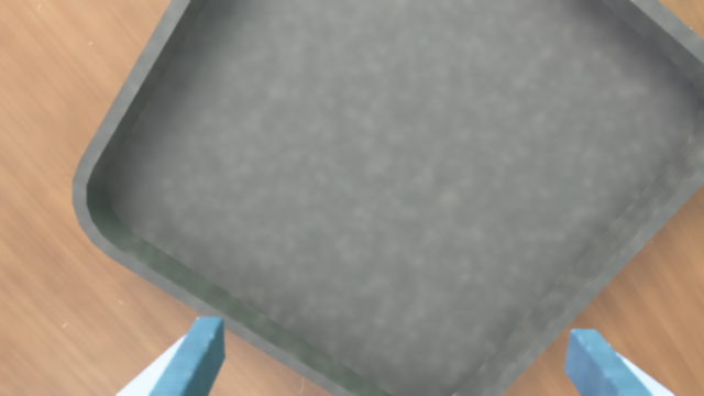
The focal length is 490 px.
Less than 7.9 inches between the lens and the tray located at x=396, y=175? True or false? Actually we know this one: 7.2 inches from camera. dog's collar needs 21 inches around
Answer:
true
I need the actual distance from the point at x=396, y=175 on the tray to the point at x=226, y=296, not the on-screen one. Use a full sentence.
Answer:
The 3D distance between the point at x=396, y=175 on the tray and the point at x=226, y=296 comes to 3.3 inches.
